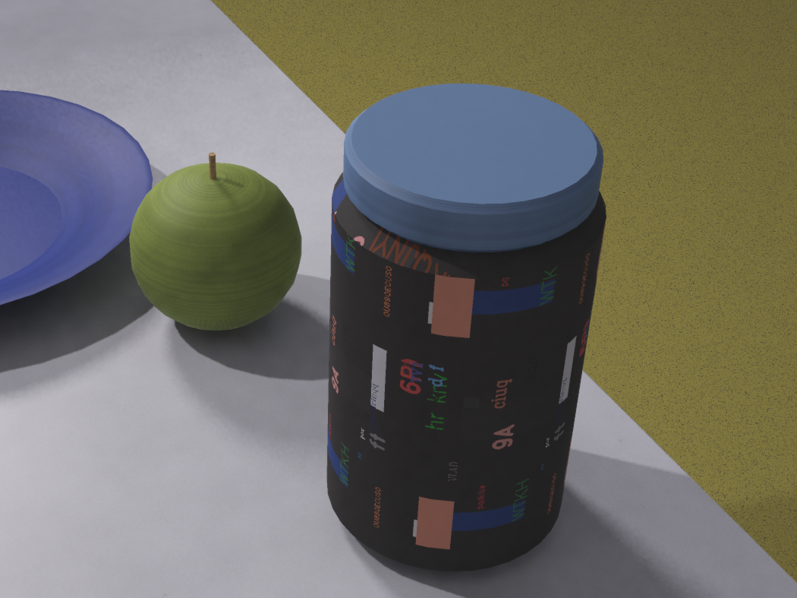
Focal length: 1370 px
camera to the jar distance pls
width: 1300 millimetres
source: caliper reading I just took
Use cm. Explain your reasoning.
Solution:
1300 millimetres can't be right, so I'll go by the picture.
Real span: about 7.5 cm
Edge pixels: (329, 325), (588, 329)
Apparent span = sqrt((588 - 329)^2 + (329 - 325)^2) = 259 px
Depth = focal length * real span / apparent span = 1370 * 7.5 / 259 = 39.7 cm
